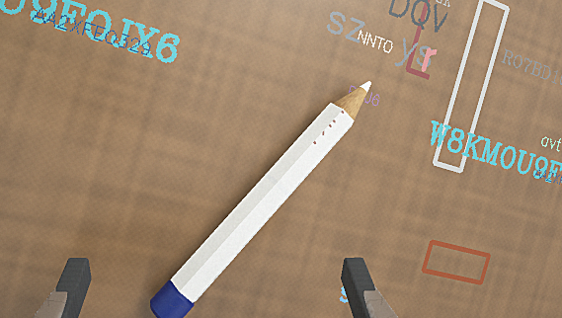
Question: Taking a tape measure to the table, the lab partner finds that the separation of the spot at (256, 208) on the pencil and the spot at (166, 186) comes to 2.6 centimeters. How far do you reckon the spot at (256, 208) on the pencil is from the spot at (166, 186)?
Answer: 2.6 centimeters

